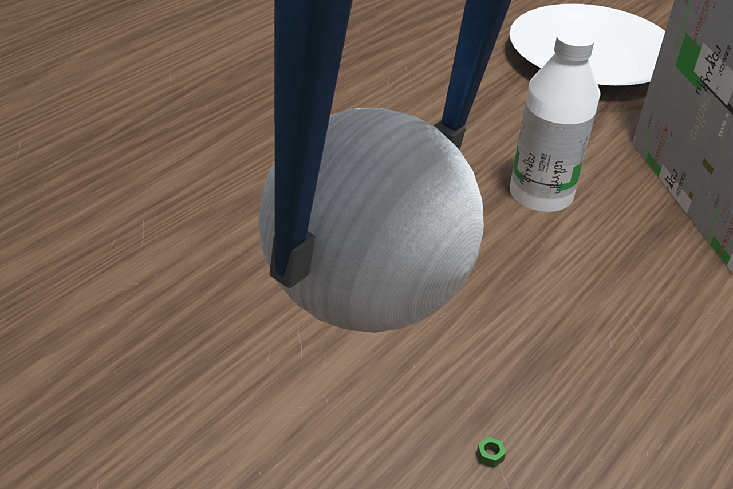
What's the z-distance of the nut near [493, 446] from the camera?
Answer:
Depth: 0.559 meters.
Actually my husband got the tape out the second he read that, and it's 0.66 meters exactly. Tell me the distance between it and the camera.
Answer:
You said it's 0.66 meters.
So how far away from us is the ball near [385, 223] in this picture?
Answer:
The camera is 0.26 meters from the ball near [385, 223].
